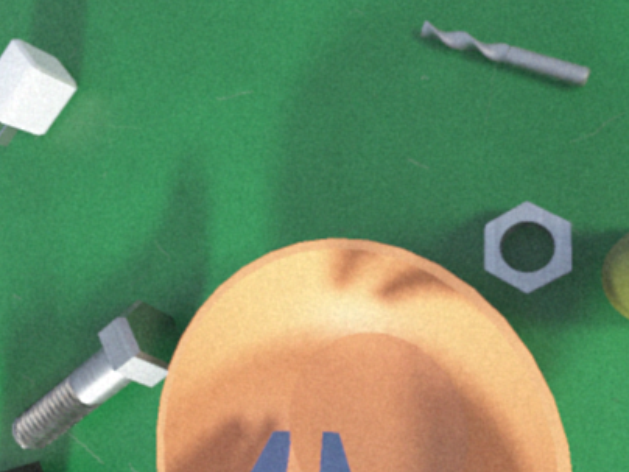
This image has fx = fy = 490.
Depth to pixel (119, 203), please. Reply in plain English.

9.9 inches.

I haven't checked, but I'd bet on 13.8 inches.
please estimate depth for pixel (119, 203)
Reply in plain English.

Approximately 9.9 inches.

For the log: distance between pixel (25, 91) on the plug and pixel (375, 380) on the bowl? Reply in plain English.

Roughly 8.8 inches in a straight line.

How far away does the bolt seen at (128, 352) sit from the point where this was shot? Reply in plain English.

7.7 inches, roughly.

